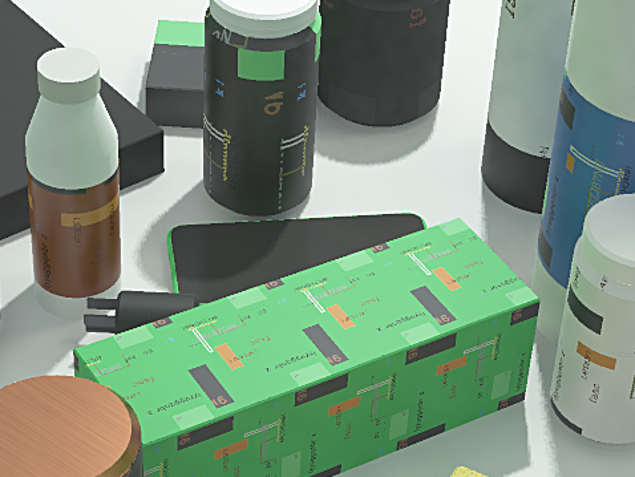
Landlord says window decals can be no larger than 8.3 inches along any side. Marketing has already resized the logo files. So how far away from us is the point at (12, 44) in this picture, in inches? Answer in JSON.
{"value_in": 46.4}

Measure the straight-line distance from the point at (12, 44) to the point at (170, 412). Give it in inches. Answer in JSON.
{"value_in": 14.4}

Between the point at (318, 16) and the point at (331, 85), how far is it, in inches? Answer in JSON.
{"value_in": 4.7}

